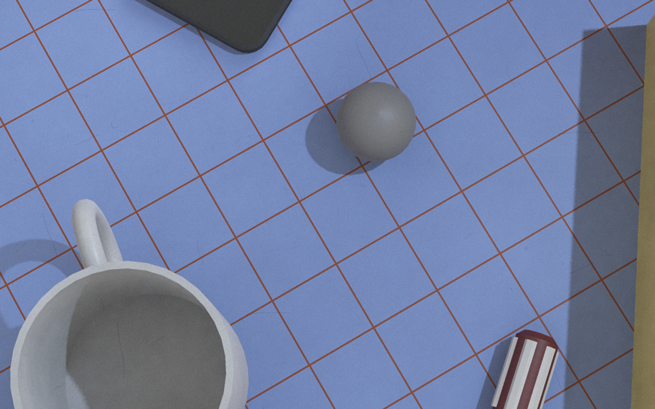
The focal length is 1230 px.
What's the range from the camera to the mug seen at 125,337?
approx. 57.6 centimeters
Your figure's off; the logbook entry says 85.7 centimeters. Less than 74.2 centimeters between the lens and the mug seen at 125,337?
no
